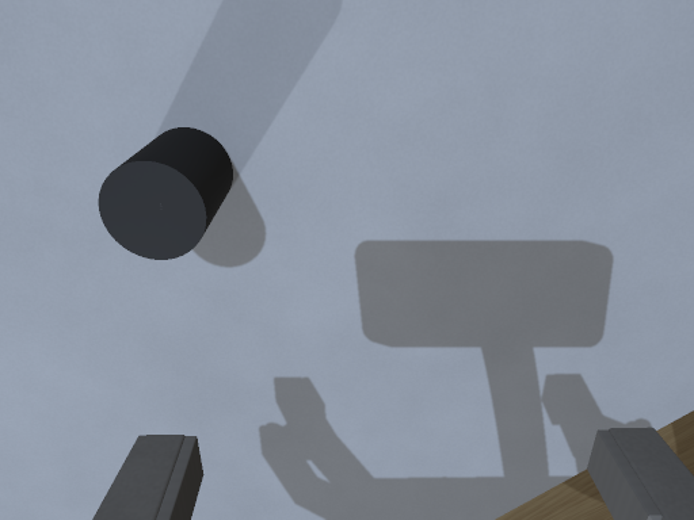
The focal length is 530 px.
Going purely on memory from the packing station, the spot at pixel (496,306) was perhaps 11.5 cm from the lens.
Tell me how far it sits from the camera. About 15.4 cm.
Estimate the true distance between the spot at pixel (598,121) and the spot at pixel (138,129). About 11.4 cm.
